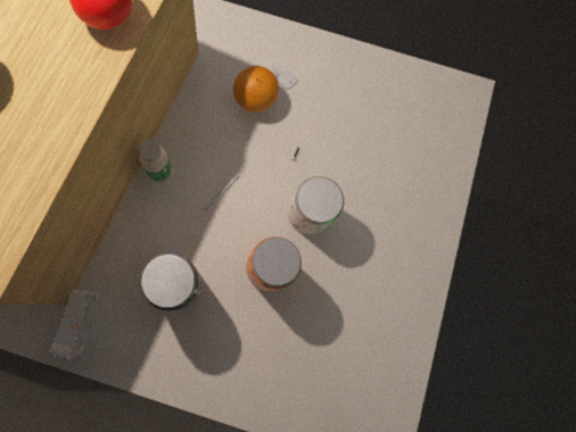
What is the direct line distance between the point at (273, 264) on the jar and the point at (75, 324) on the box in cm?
30.5
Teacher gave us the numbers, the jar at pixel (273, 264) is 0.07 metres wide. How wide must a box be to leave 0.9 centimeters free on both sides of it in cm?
8.8
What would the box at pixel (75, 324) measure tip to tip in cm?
9.4
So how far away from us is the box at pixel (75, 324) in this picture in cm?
72.2
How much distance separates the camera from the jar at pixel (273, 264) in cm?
68.1
